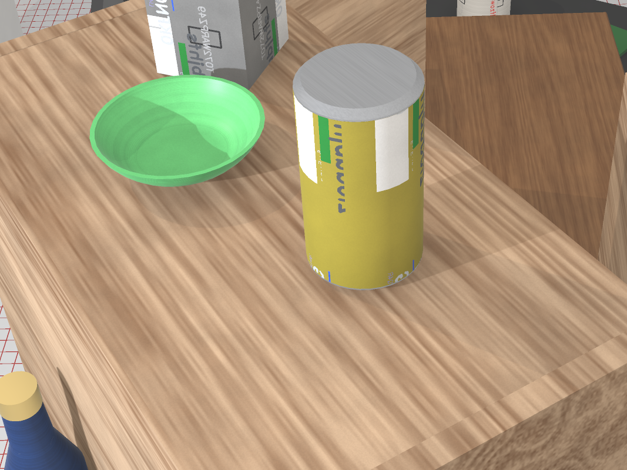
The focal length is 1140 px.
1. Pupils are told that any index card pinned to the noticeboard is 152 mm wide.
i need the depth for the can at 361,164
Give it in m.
0.564 meters
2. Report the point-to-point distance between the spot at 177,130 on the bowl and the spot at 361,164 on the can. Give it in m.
0.213 meters
